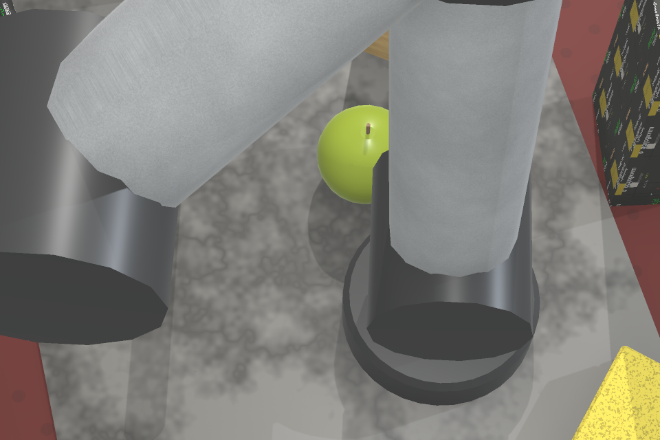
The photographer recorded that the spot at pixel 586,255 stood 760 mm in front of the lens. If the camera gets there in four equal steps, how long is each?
190 mm
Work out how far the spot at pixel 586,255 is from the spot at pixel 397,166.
approximately 224 mm
